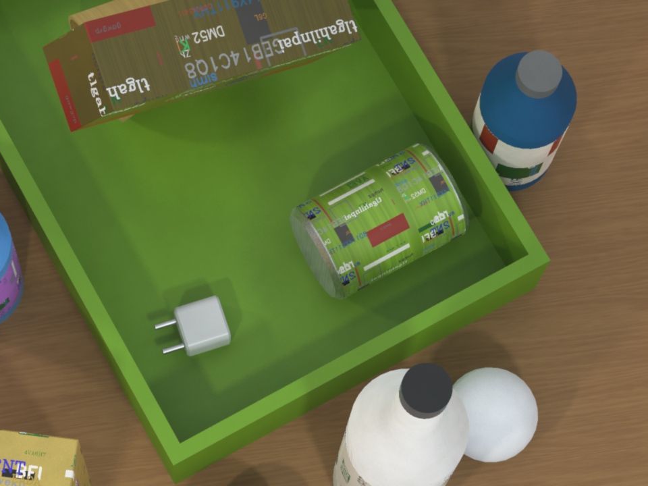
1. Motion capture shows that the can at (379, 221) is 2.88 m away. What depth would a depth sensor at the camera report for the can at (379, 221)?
2.88 m
